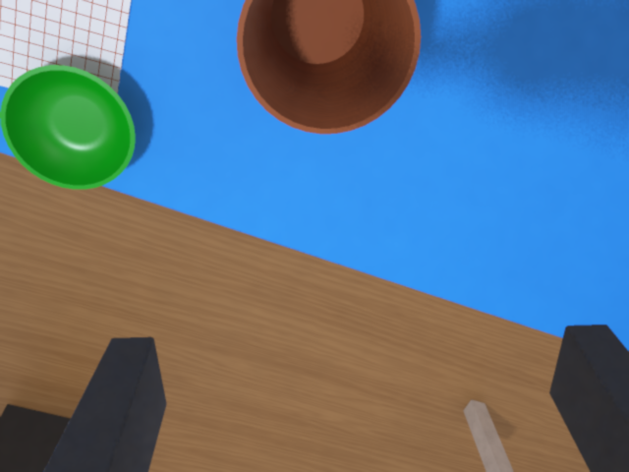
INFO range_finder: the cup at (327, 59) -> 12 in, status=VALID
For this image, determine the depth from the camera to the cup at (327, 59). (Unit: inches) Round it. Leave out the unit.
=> 12
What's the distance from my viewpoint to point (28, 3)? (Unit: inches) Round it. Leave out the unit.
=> 11
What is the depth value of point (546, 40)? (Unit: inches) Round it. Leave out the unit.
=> 12
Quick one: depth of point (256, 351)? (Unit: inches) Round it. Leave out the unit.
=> 48
